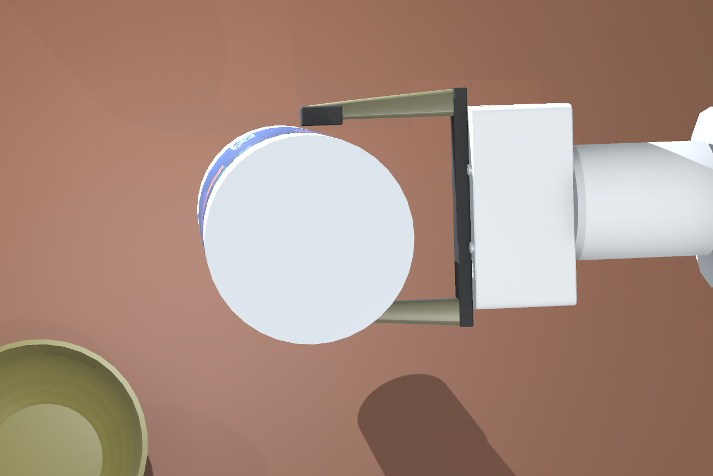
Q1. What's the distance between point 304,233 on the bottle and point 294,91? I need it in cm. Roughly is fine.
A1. 49

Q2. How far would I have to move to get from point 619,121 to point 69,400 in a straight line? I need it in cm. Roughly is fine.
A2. 37

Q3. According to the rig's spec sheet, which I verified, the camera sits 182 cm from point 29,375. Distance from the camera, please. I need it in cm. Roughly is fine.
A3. 182

